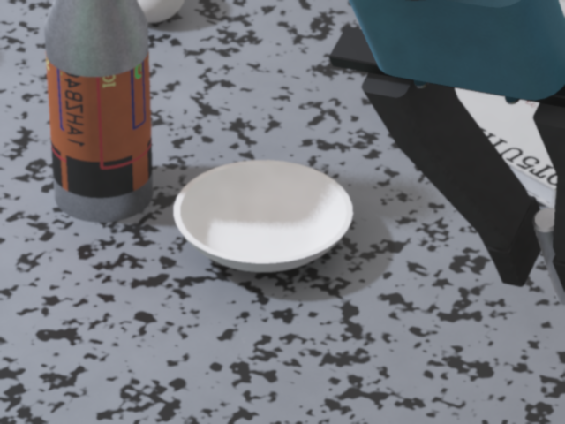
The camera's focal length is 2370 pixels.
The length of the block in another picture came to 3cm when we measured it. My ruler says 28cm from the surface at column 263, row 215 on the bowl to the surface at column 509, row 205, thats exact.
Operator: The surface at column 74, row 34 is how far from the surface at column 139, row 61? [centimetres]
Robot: 3cm
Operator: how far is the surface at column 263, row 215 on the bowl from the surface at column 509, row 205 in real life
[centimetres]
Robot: 28cm
